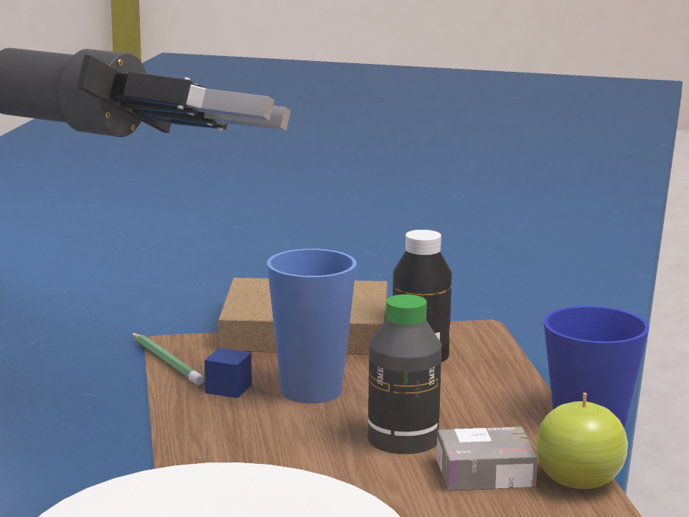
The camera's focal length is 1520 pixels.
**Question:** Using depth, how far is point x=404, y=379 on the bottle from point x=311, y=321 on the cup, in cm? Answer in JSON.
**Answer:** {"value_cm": 11.1}

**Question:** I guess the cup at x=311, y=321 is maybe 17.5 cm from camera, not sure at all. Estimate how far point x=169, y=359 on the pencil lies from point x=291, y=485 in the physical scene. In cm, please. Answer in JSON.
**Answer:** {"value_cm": 27.8}

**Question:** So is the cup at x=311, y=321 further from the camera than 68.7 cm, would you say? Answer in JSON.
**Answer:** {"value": true}

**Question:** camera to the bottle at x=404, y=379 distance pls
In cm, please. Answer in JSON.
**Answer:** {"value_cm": 111.3}

